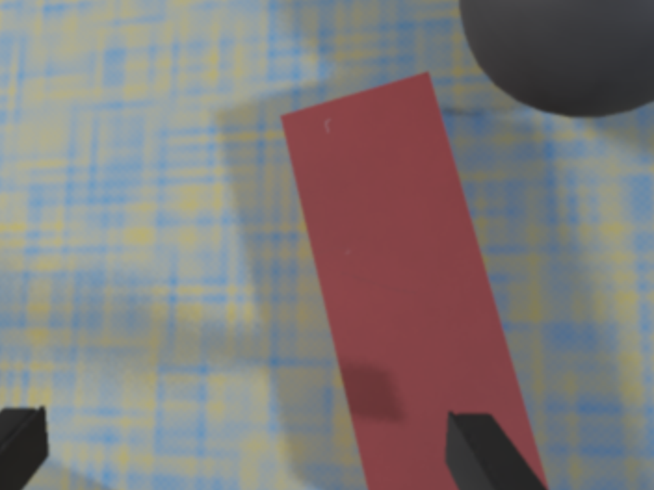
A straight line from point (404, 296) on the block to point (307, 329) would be 3.7 cm long.
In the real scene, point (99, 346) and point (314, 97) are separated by 10.6 cm, point to point.
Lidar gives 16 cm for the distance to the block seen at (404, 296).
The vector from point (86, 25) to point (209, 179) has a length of 7.3 cm.
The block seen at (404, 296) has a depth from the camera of 16 cm.
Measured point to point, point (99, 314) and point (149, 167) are 5 cm apart.
